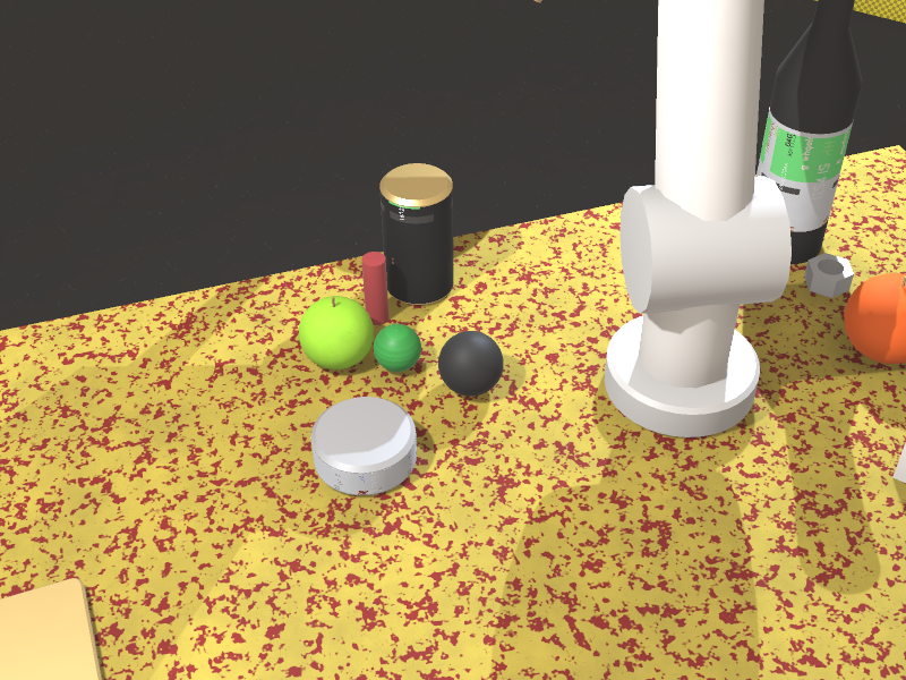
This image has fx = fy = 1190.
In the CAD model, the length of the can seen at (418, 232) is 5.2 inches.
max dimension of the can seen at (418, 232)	5.2 inches
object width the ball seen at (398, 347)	1.6 inches
